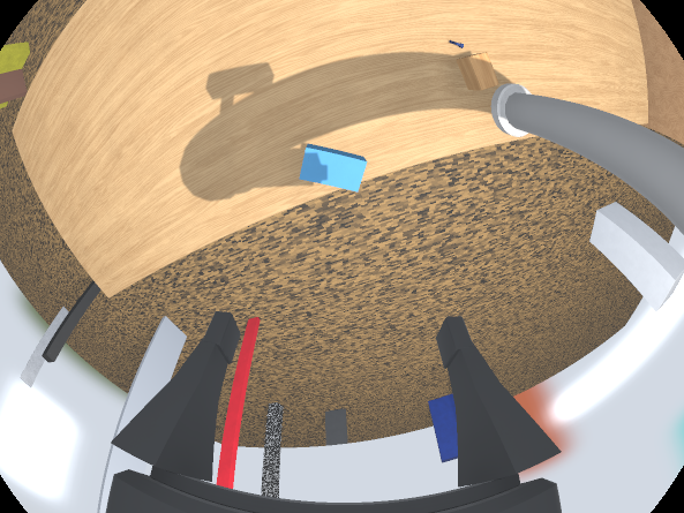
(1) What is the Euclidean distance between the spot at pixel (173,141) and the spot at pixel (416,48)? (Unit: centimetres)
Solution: 38.3
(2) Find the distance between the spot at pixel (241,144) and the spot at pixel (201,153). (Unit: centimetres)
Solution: 6.9
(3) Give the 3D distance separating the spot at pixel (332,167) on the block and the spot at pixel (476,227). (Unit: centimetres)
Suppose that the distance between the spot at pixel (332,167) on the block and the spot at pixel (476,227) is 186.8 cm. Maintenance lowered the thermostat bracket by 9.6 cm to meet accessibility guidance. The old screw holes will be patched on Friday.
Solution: 186.8
